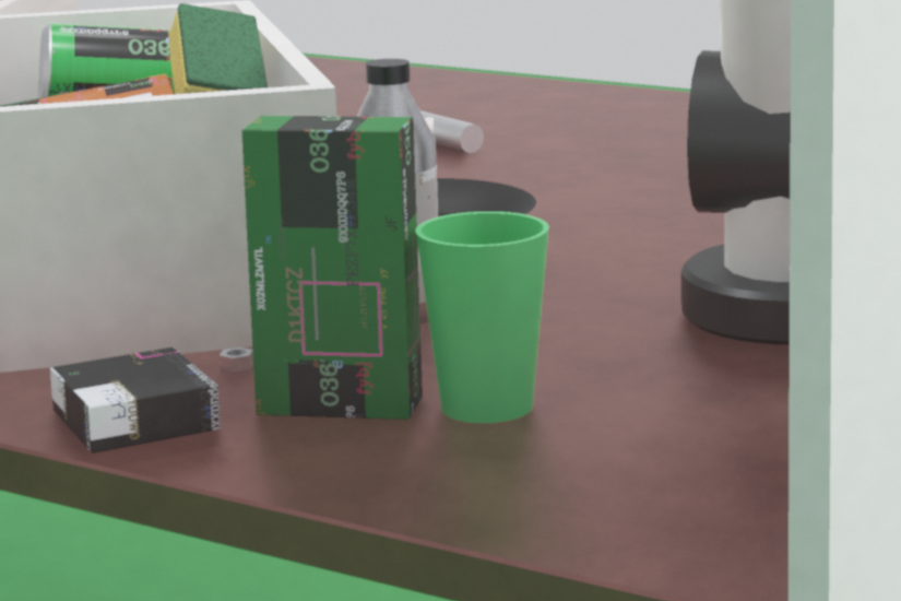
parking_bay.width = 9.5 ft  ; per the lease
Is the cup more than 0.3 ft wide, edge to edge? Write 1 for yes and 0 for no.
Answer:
0
